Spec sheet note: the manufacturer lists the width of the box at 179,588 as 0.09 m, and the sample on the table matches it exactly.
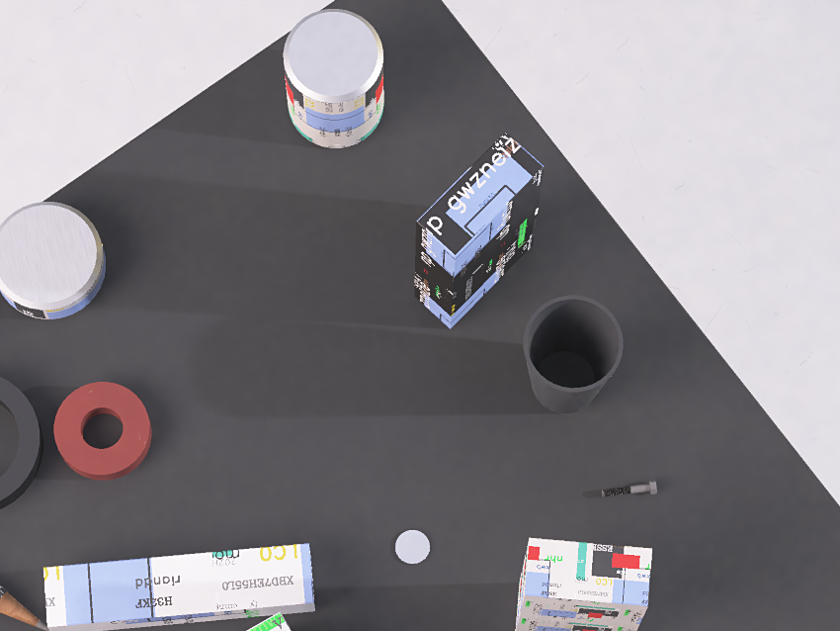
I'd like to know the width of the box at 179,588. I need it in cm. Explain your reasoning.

True span = 9.0 cm (given)
There's nothing to calculate: the width is 9.0 cm.
